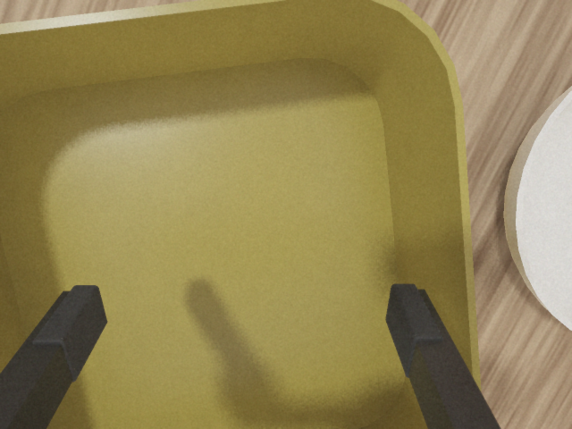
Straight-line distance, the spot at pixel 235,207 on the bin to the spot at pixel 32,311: 12.6 cm.
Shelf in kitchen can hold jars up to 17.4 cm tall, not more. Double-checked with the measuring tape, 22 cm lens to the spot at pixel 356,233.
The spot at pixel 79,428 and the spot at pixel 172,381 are 6.1 cm apart.
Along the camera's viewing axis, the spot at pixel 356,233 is 22 cm out.
